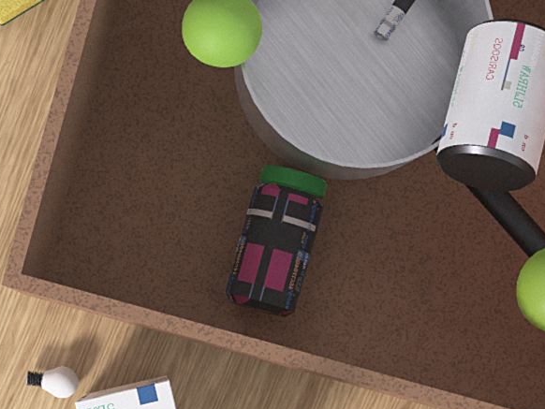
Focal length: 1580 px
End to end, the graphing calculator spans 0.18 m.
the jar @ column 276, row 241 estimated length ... 0.12 m
